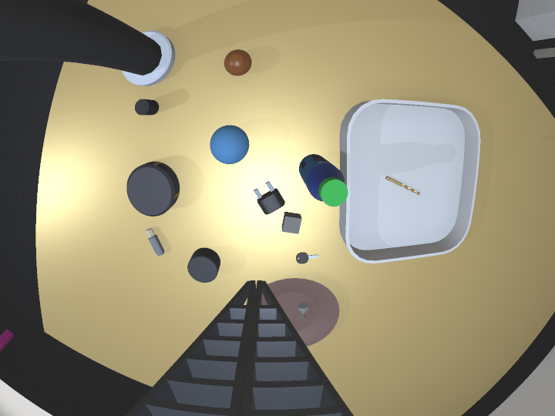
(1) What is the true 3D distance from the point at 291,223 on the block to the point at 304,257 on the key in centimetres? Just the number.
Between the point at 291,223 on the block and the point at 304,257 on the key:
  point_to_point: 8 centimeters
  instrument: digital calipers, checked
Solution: 8
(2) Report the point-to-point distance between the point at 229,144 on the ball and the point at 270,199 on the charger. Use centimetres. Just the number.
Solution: 10.7
